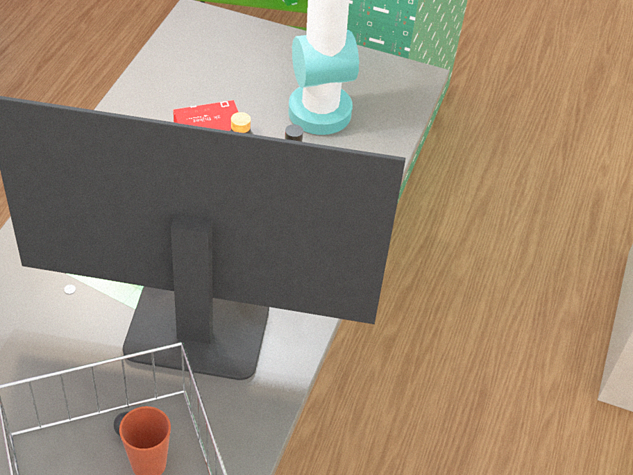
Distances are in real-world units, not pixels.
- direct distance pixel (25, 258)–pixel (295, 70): 0.67 meters
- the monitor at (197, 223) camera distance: 1.47 meters
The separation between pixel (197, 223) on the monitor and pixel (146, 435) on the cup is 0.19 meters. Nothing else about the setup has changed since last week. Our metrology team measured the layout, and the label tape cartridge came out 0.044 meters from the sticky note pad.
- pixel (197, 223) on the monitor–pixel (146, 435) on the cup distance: 0.19 meters
